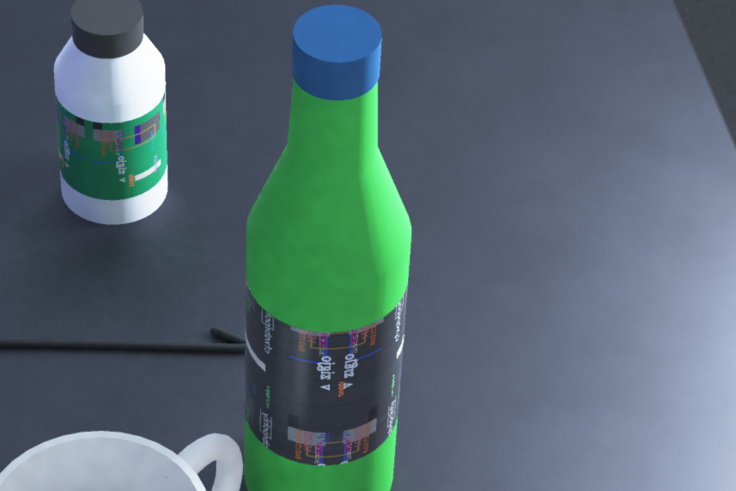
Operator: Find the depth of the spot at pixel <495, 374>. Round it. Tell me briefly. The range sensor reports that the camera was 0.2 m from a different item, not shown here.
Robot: Estimated at 1.04 m.
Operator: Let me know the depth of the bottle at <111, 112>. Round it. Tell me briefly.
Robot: 1.05 m or so.
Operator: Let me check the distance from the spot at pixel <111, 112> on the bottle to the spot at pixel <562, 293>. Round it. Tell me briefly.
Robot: Approximately 0.21 m.
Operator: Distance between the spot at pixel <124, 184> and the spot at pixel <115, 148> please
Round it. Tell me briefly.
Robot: 0.02 m
